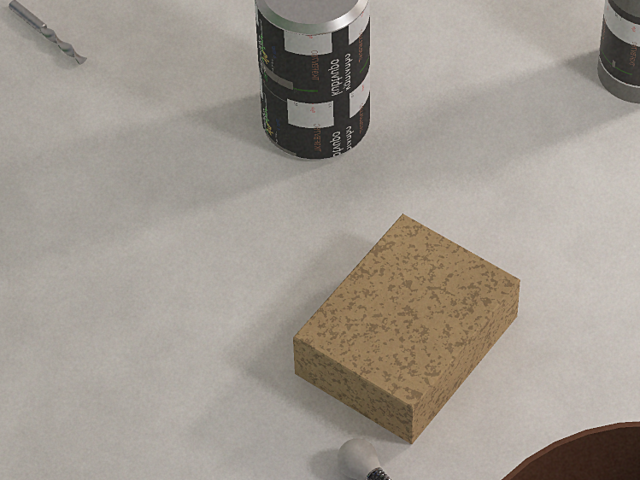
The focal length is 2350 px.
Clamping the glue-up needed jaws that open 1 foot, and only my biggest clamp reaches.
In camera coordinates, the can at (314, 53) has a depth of 4.4 feet.
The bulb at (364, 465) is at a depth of 4.2 feet.
